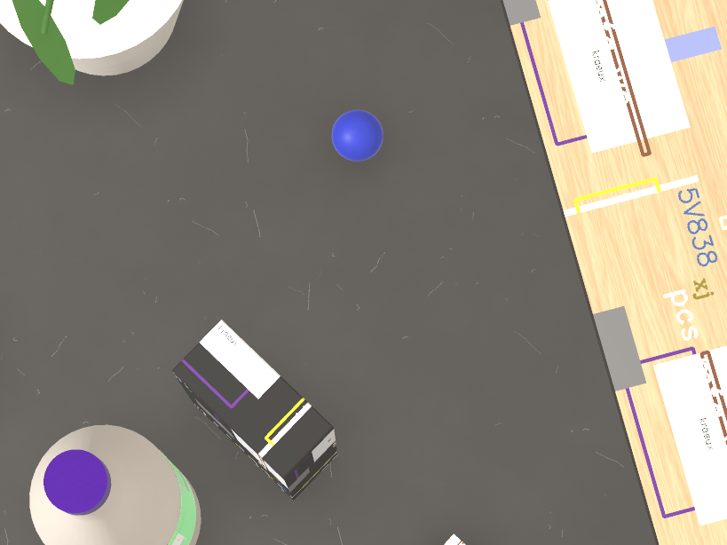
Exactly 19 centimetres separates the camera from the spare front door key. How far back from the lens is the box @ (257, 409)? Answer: Estimated at 123.4 centimetres.
